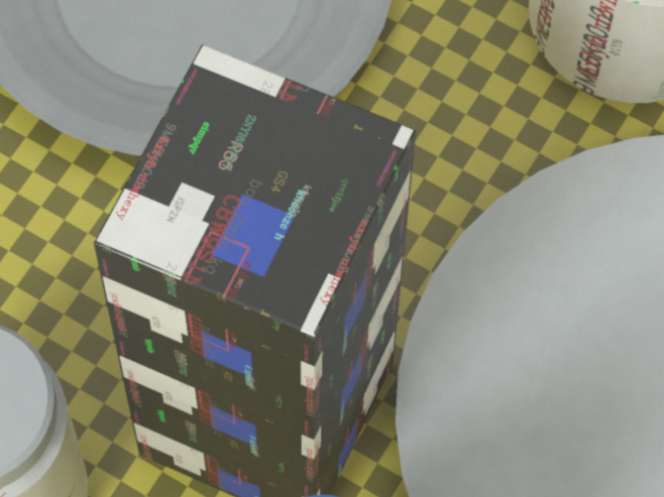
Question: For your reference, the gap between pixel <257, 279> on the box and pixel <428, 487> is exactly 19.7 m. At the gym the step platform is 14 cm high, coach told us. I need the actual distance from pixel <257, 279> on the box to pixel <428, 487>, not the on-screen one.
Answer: About 19.7 cm, going by the photo. Is 19.7 m a typo?

